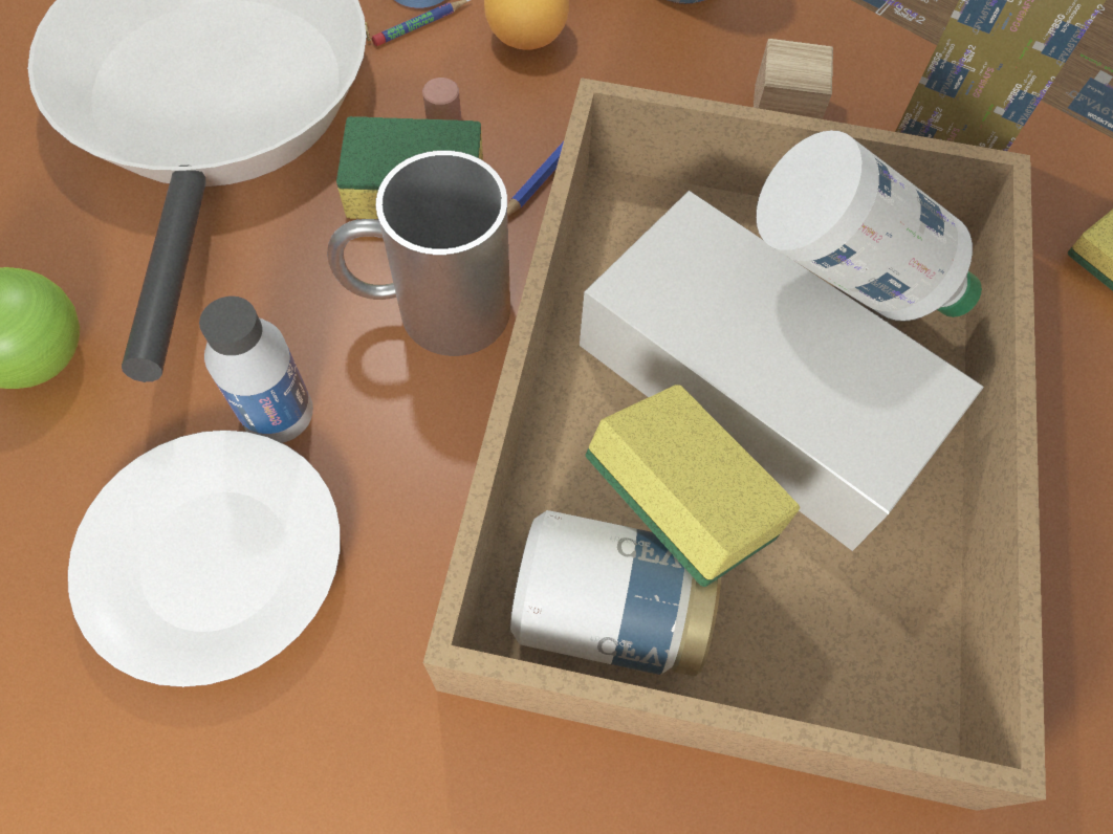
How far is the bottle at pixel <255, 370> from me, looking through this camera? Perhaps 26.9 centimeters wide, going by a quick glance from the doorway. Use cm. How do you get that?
True span ≈ 4.3 cm
Endpoints: (218, 387), (289, 351)
Span in the image = √((289 - 218)² + (387 - 351)²) = 80 px
Focal length ≈ 940 px
Depth = focal length · true span / span in the image = 940 · 4.3 / 80 = 50.5 cm
